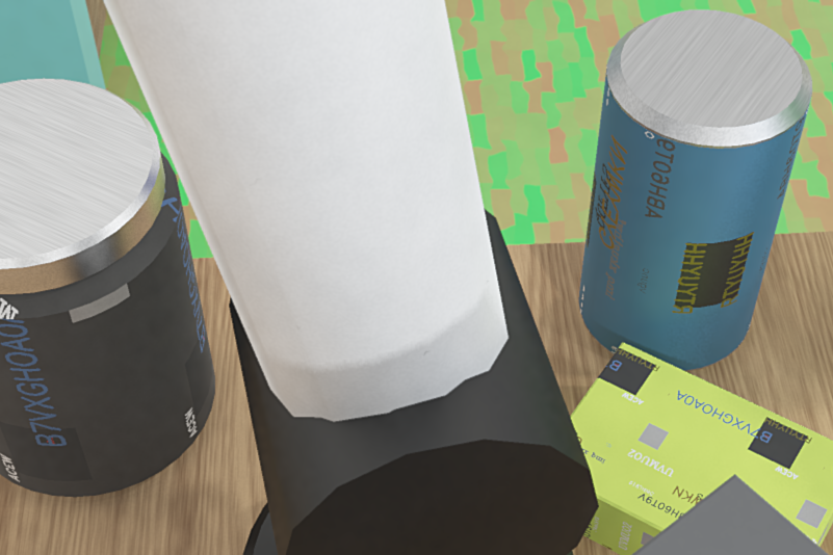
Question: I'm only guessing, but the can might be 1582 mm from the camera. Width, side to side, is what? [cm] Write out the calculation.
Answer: Depth ≈ 48.0 cm
Opposite edges: (595, 166), (780, 208)
Apparent size = √((780 − 595)² + (208 − 166)²) = 190 px
Focal length ≈ 1430 px
Real size = depth × apparent size ÷ focal length = 48.0 × 190 ÷ 1430 = 6.4 cm
